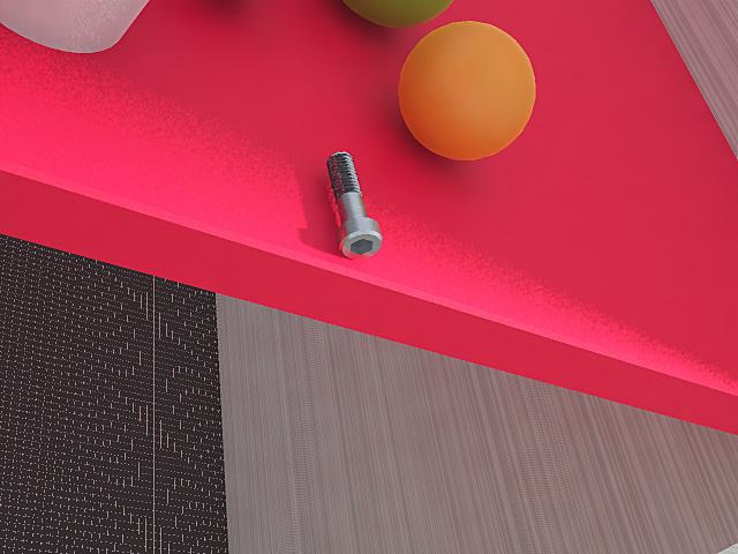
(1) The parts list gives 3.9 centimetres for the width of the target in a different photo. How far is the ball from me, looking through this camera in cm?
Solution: 36.7 centimetres
